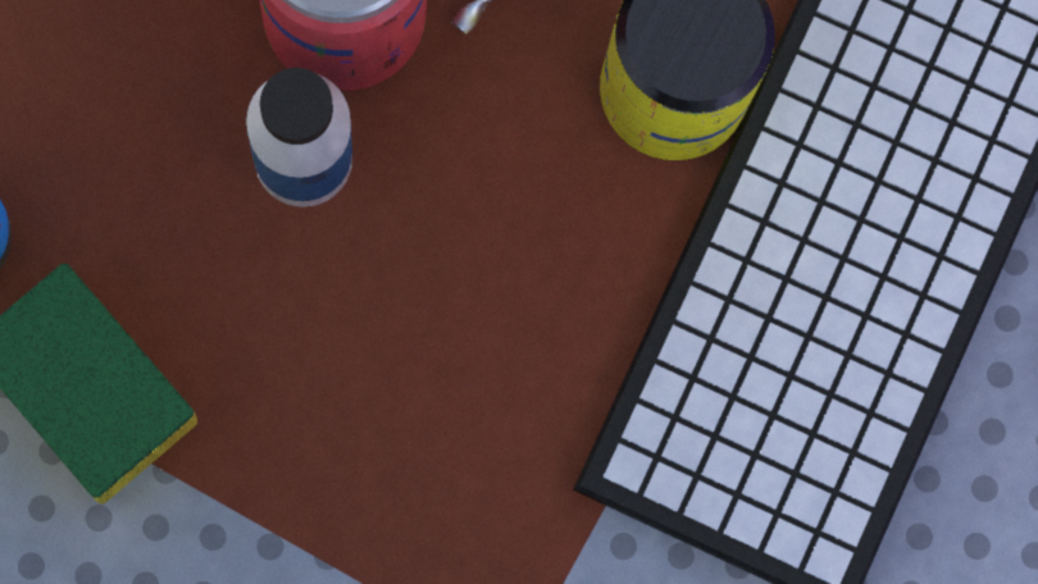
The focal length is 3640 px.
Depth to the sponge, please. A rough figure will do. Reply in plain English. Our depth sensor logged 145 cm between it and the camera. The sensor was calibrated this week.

The sponge sits 145 cm from the camera.

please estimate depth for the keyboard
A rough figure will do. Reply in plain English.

The scene depth at the keyboard is 149 cm.

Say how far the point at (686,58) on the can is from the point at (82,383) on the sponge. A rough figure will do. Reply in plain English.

In the real scene, the point at (686,58) on the can and the point at (82,383) on the sponge are separated by 27 cm, point to point.

